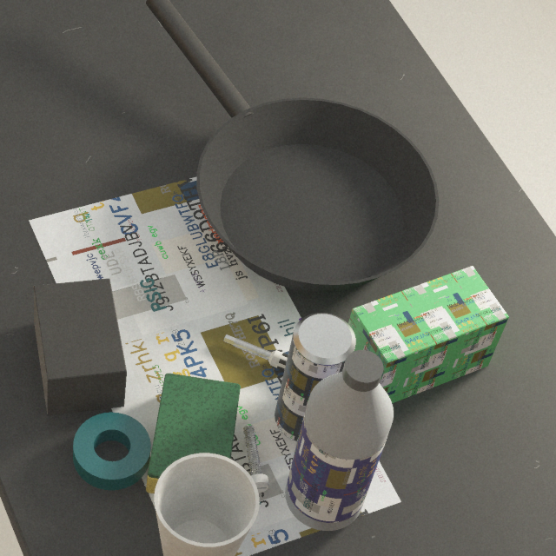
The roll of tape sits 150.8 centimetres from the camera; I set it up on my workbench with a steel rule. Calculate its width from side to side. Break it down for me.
Distance from the camera: about 150.8 cm (as stated)
Edge pixels: (73, 451), (149, 451)
Size in pixels = 149 - 73 = 76 px
Focal length: about 1480 px
Real size = distance from the camera * size in pixels / focal length = 150.8 * 76 / 1480 = 7.7 cm
